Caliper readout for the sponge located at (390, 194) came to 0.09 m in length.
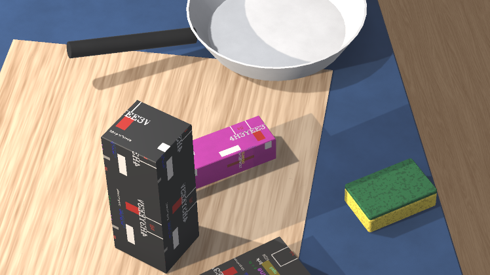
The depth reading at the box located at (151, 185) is 1.57 m.
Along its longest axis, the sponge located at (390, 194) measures 0.09 m.
